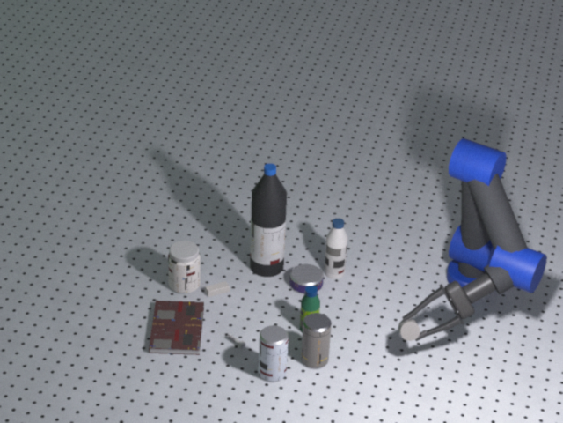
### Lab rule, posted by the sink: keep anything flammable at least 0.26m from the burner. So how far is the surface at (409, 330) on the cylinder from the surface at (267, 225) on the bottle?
A string stretched from the surface at (409, 330) on the cylinder to the surface at (267, 225) on the bottle would measure 0.46m.

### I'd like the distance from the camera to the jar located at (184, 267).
Along the camera's viewing axis, the jar located at (184, 267) is 3.27m out.

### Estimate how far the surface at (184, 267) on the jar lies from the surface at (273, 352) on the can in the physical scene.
Measured in 3D, the distance from the surface at (273, 352) on the can to the surface at (184, 267) on the jar is 0.38m.

